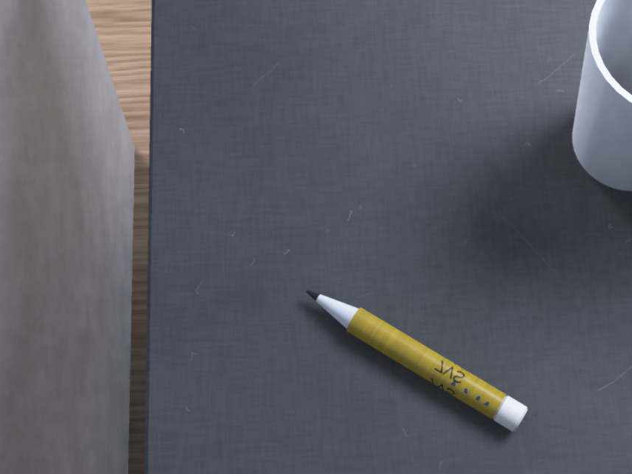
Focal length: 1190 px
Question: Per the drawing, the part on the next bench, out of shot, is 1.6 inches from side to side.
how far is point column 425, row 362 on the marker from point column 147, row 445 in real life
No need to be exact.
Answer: 5 inches

